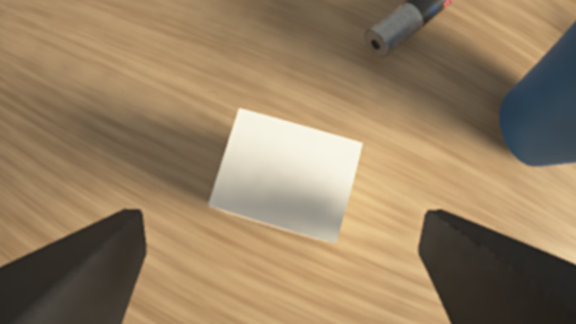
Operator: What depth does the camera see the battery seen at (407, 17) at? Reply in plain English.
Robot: Somewhere near 19.6 cm.
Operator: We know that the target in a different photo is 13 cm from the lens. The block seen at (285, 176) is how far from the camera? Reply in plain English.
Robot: Roughly 13.6 cm from the viewpoint.
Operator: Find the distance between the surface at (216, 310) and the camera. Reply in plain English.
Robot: I'd say 18.1 cm.
